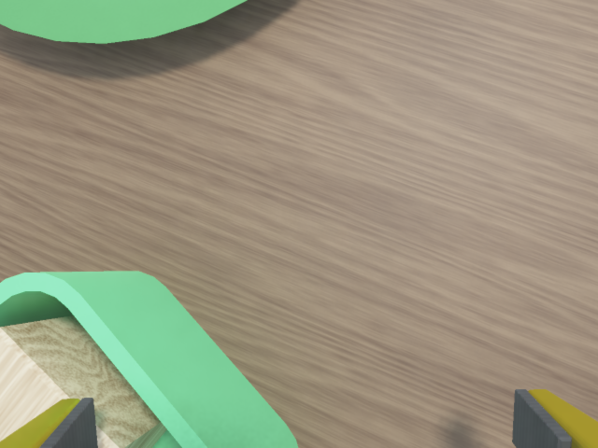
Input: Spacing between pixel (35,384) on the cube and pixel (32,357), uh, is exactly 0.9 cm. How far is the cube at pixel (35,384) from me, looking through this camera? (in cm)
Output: 15.4
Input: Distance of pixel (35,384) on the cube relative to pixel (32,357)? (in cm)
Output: 0.9
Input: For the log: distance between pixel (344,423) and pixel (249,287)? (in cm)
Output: 6.8
